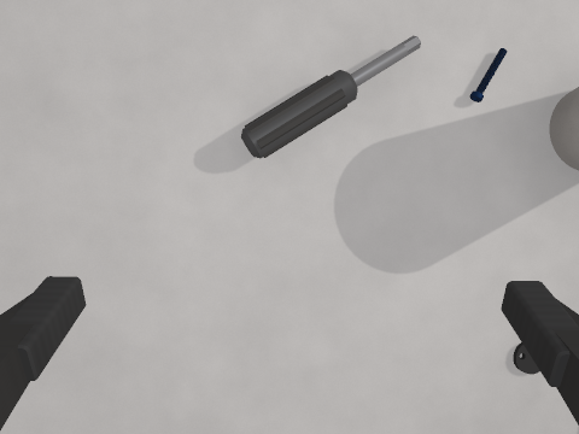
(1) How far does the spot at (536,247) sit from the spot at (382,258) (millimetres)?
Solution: 100 millimeters
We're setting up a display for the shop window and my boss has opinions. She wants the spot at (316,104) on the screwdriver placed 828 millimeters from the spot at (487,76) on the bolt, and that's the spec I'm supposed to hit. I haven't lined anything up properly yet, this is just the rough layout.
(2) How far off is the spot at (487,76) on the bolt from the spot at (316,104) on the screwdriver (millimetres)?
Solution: 112 millimeters
